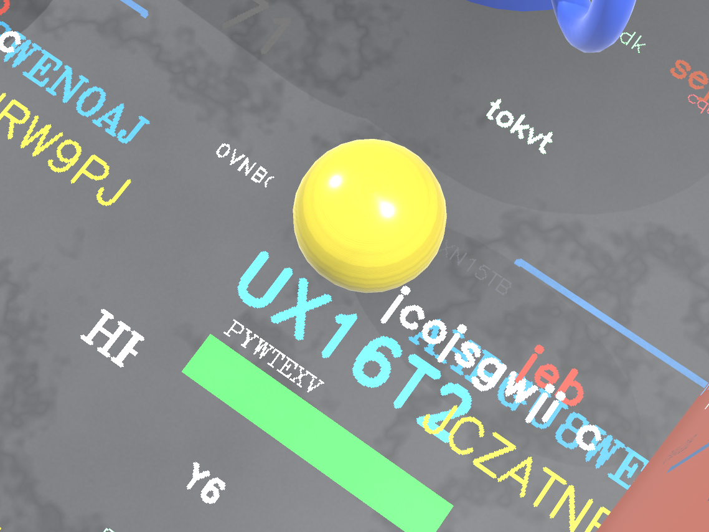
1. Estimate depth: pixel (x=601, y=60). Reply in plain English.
The distance between the lens and pixel (x=601, y=60) is 38.7 centimetres.
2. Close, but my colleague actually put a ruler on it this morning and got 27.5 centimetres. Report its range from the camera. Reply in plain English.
The distance between the lens and pixel (x=601, y=60) is 27.5 centimetres.
